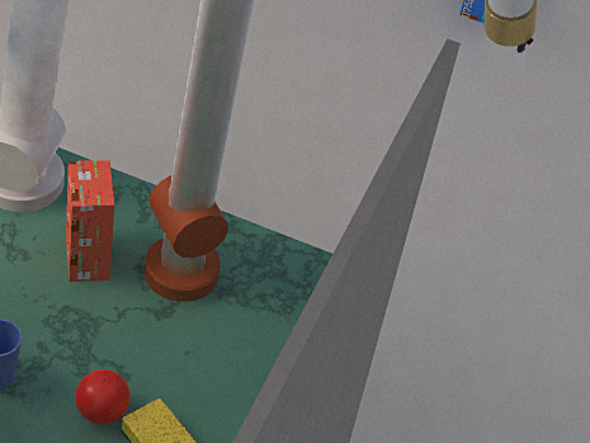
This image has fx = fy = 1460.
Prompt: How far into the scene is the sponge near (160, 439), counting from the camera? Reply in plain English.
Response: The camera is 2.1 metres from the sponge near (160, 439).

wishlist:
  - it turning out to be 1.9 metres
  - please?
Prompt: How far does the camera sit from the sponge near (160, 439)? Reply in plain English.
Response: The sponge near (160, 439) sits about 2.1 metres away.

